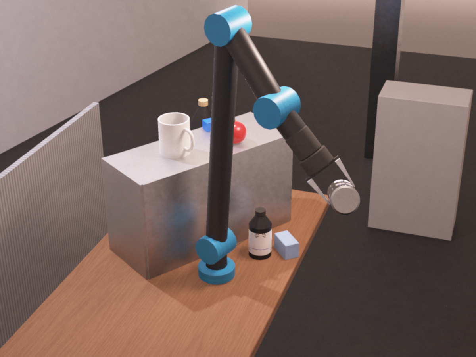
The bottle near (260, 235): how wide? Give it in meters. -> About 0.06 m
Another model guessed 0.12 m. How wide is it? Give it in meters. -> About 0.06 m
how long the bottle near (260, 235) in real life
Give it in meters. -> About 0.15 m
